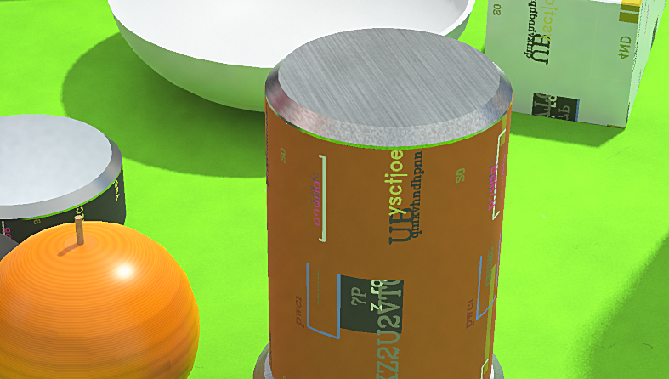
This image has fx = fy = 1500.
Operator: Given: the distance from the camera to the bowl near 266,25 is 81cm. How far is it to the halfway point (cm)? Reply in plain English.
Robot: That comes to 40.5cm.
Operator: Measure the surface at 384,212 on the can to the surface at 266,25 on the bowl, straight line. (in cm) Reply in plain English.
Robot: I get 39.7cm.
